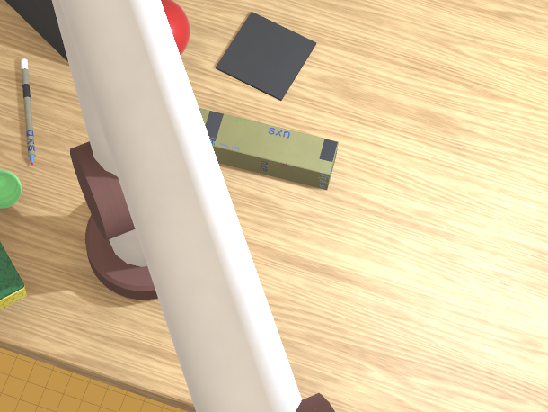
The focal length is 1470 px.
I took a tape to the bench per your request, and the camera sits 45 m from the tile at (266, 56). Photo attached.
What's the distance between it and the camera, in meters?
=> That 45 m doesn't fit this picture. I'd estimate 1.756 m.
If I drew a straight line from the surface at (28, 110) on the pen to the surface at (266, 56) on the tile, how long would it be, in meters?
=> 0.29 m
